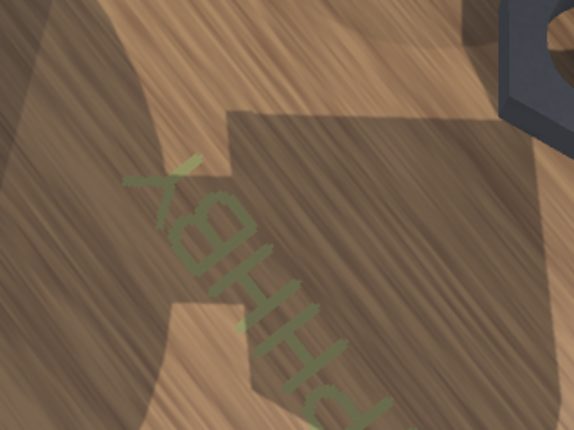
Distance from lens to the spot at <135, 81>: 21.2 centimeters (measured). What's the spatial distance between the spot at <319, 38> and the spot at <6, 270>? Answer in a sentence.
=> Measured in 3D, the distance from the spot at <319, 38> to the spot at <6, 270> is 6.4 centimeters.
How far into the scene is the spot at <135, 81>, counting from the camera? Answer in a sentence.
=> The camera sees the spot at <135, 81> at a depth of 21.2 centimeters.
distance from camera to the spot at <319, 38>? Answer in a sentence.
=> The spot at <319, 38> has a depth from the camera of 21.1 centimeters.
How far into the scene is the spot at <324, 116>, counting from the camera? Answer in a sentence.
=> The scene depth at the spot at <324, 116> is 20.9 centimeters.
